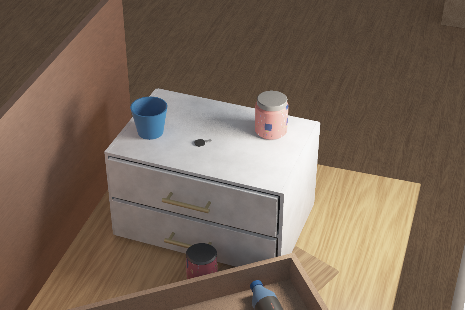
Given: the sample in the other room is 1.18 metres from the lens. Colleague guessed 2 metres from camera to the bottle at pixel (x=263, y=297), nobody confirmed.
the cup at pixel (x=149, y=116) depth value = 2.14 metres
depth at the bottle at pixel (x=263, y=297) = 2.05 metres
